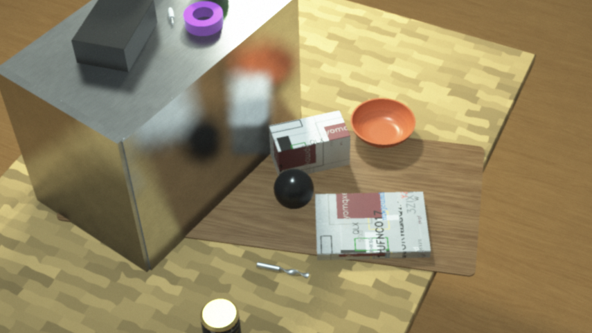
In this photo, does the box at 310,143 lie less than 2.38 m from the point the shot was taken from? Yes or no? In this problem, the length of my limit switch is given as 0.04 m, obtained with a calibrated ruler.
Yes.
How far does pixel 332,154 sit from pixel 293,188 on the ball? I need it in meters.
0.12 m.
